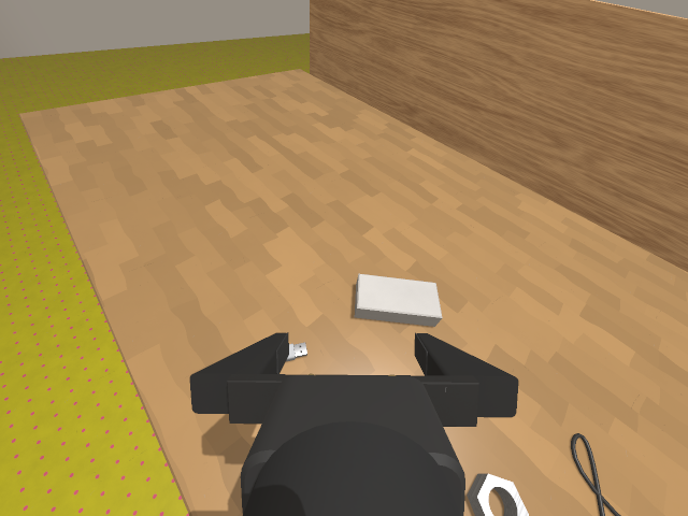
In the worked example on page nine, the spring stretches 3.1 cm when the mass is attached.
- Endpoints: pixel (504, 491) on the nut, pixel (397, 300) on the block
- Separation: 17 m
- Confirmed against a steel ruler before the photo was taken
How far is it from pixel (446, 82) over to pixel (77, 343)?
Just about 146.2 cm.
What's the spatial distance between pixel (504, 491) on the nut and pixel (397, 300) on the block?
It looks closer to 16.9 cm, so I'd double-check that 17 m.
